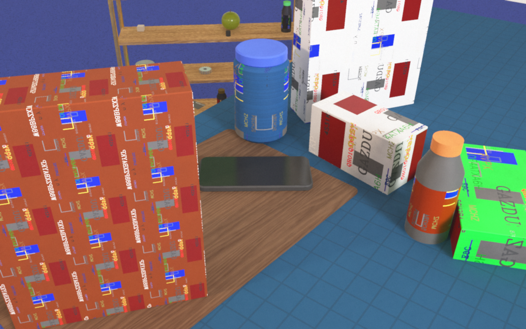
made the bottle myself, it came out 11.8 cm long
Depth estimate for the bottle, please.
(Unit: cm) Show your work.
True size ~ 11.8 cm (your figure)
Edge pixels: (422, 242), (450, 131)
Apparent size = sqrt((450 - 422)**2 + (242 - 131)**2) = 114 px
Focal length ~ 510 px
Distance = focal length * true size / apparent size = 510 * 11.8 / 114 = 52.8 cm
